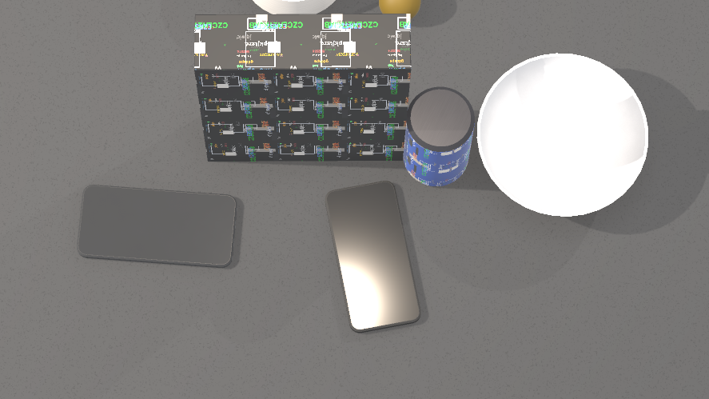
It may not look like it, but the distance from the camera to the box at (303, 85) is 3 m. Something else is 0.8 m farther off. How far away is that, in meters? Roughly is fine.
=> 3.8 m
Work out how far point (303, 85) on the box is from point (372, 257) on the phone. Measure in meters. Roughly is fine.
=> about 0.3 m
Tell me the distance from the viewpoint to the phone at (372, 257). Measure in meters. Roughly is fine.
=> about 3.2 m
